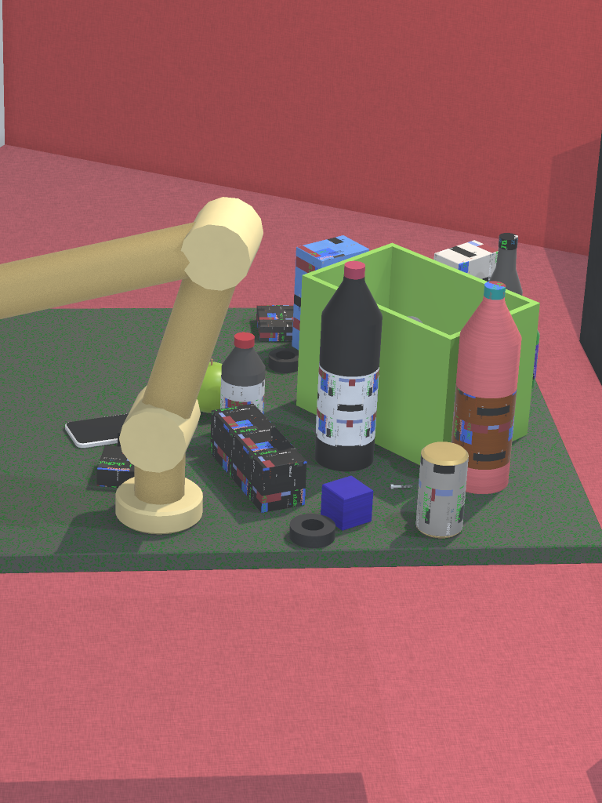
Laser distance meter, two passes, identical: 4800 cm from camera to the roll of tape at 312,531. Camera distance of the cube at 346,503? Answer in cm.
315 cm
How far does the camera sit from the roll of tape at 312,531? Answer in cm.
About 312 cm, going by the photo. Is 4800 cm a typo?
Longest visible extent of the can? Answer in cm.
13 cm
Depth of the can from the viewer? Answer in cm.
312 cm
